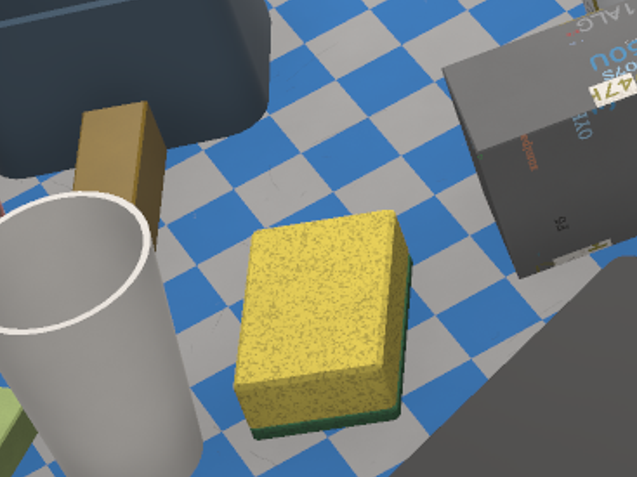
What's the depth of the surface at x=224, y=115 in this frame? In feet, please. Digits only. 6.5
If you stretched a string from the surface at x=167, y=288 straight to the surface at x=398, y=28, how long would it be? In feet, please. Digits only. 0.6
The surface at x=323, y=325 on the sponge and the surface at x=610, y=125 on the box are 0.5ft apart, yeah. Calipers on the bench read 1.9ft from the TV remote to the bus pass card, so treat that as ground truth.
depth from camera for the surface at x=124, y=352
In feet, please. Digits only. 6.1
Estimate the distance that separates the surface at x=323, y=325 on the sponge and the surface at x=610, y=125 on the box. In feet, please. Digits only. 0.5
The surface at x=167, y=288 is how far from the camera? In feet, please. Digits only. 6.7
